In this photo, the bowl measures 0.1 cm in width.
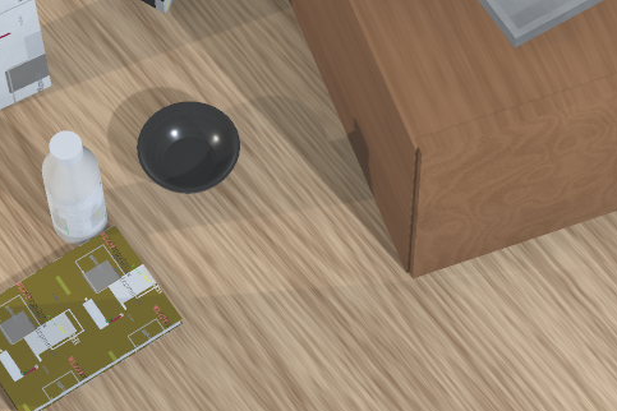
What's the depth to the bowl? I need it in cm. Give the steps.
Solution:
0.1 cm can't be right, so I'll go by the picture.
Real size: about 9.9 cm
Opposite edges: (137, 147), (239, 147)
Size in pixels = 239 - 137 = 102 px
Focal length: about 2430 px
Depth = focal length * real size / size in pixels = 2430 * 9.9 / 102 = 235.9 cm
